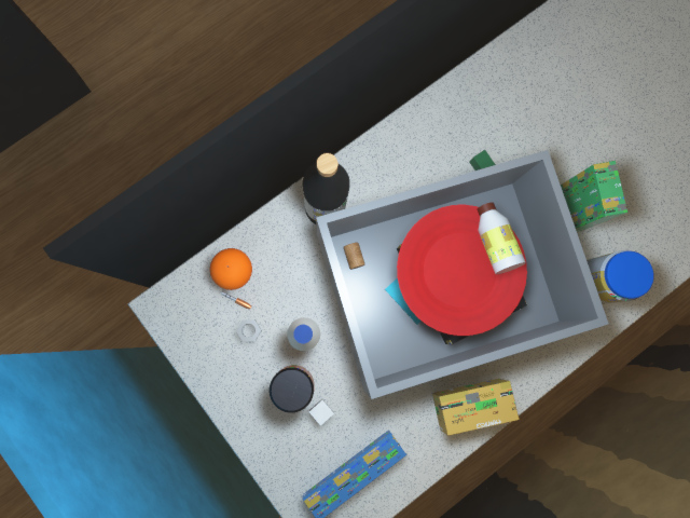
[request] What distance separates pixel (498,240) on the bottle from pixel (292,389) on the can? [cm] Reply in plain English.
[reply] Between pixel (498,240) on the bottle and pixel (292,389) on the can, the distance is 41.6 centimeters.
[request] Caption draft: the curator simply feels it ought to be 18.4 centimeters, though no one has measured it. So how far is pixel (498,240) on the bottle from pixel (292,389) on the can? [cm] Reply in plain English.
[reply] Measured point to point, pixel (498,240) on the bottle and pixel (292,389) on the can are 41.6 centimeters apart.
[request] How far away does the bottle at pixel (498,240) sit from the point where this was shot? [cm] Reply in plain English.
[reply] The camera depth at the bottle at pixel (498,240) is 103.4 centimeters.
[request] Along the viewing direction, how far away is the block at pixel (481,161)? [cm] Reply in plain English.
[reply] The distance between the lens and the block at pixel (481,161) is 118.5 centimeters.
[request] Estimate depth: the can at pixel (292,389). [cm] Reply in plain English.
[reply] Relative to the camera, the can at pixel (292,389) sits at a depth of 104.4 centimeters.
